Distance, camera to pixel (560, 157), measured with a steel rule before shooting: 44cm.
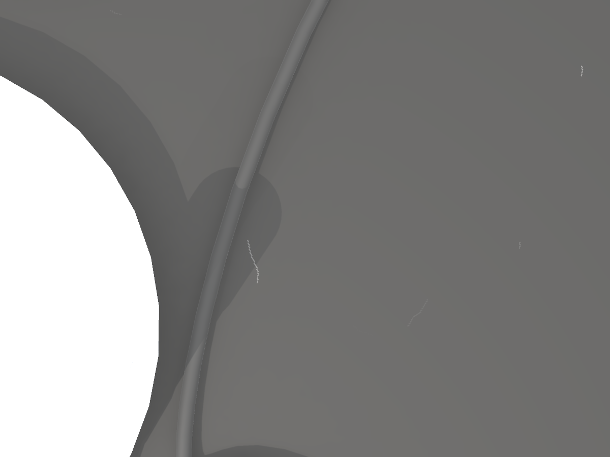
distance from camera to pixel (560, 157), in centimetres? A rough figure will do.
44cm
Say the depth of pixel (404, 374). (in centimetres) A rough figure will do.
43cm
